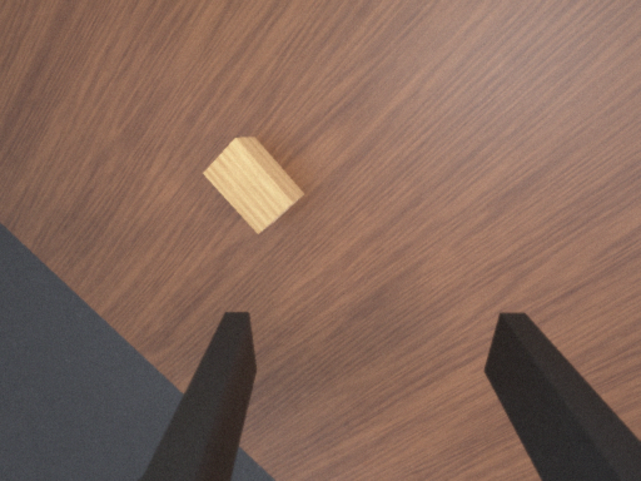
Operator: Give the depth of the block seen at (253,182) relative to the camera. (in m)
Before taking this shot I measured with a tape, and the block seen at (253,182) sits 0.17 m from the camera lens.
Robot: 0.17 m
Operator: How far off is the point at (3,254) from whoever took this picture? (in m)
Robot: 1.35 m
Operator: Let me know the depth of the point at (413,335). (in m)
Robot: 0.21 m
